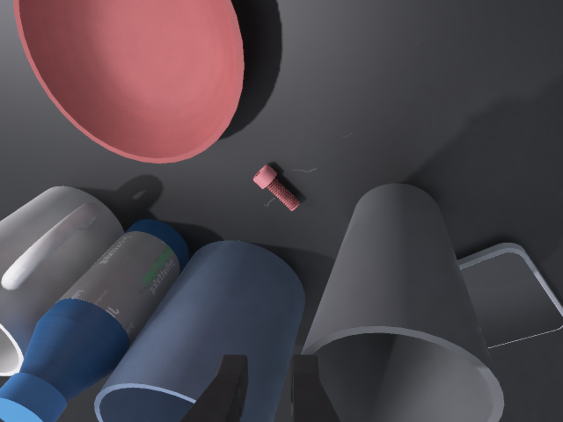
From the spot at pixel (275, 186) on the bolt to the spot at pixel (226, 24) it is 0.089 metres.
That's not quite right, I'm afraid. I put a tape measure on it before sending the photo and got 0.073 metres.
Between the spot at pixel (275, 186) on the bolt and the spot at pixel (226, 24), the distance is 0.073 metres.
